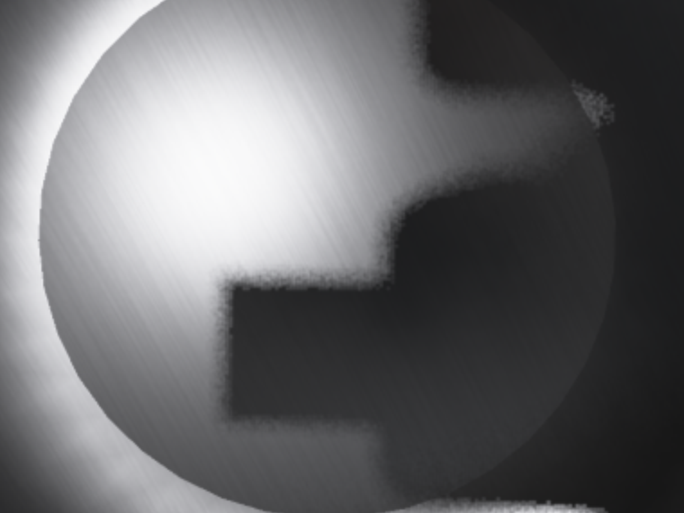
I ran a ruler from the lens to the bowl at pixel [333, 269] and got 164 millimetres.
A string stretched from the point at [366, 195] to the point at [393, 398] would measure 39 millimetres.
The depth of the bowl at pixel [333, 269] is 164 millimetres.
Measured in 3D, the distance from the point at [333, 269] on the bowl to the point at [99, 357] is 48 millimetres.
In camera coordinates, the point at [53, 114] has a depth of 159 millimetres.
